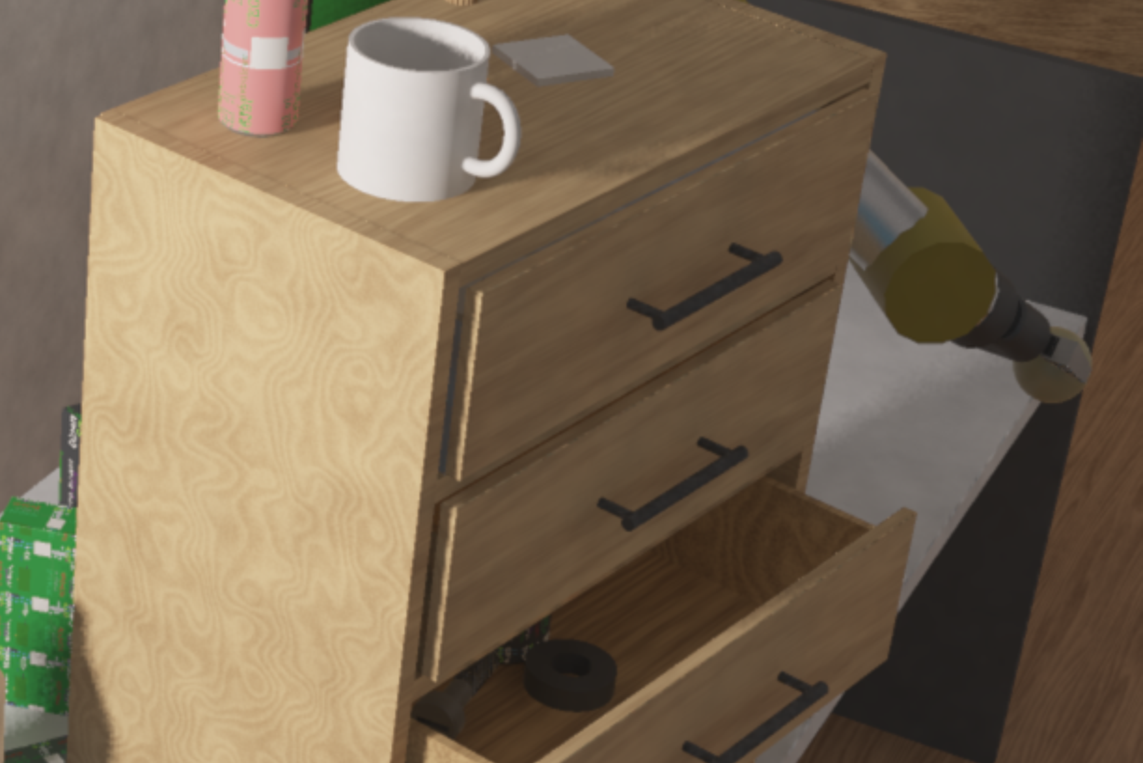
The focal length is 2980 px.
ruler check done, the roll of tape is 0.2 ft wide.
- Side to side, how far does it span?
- 0.2 ft.
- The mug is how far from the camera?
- 5.5 ft.
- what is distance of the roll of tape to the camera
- 6.5 ft.
